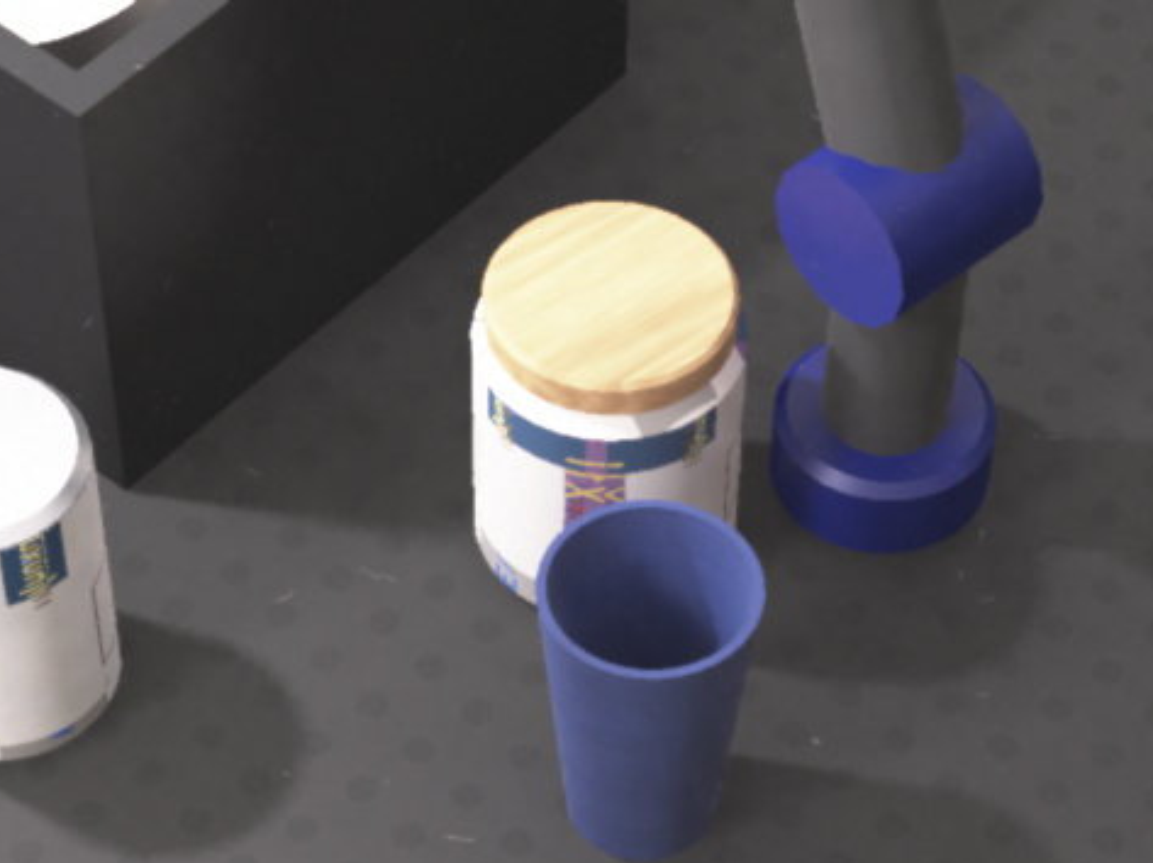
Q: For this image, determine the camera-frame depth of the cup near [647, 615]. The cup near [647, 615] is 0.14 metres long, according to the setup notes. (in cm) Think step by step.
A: Actual size = 14.0 cm (your figure)
Opposite edges: (650, 500), (650, 859)
Size in pixels = 859 − 500 = 359 px
Focal length ≈ 3970 px
Depth = focal length × actual size ÷ size in pixels = 3970 × 14.0 ÷ 359 = 154.8 cm
